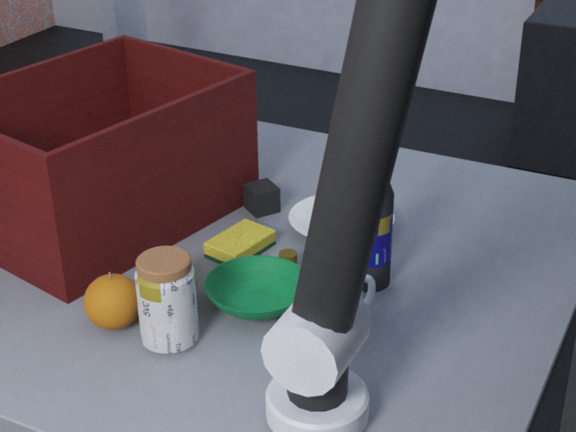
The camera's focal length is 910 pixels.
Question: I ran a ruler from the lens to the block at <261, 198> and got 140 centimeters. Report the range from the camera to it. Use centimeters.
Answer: 140 centimeters

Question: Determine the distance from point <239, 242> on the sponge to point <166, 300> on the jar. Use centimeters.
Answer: 25.1 centimeters

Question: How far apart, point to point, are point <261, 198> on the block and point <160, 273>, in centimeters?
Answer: 37.3 centimeters

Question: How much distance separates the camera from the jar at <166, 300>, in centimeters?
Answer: 106.9 centimeters

